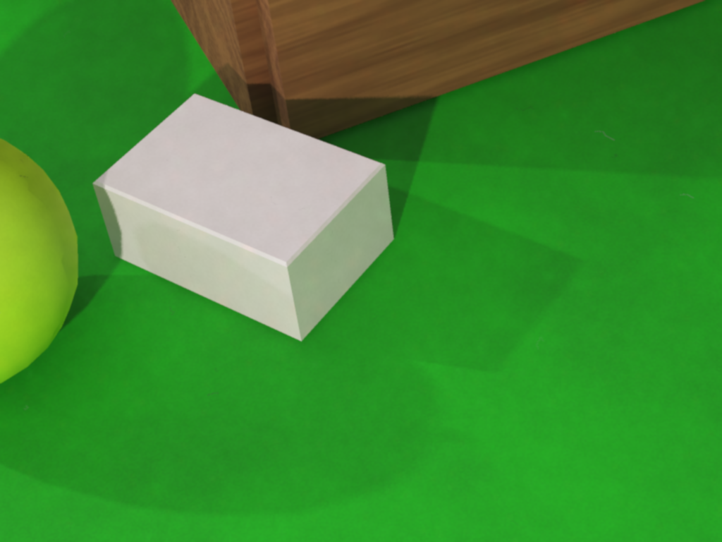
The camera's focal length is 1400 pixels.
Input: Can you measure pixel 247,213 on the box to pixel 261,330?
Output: Around 0.035 meters
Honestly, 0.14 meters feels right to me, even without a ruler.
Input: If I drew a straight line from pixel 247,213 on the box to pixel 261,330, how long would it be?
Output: Around 0.035 meters
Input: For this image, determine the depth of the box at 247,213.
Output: Around 0.389 meters
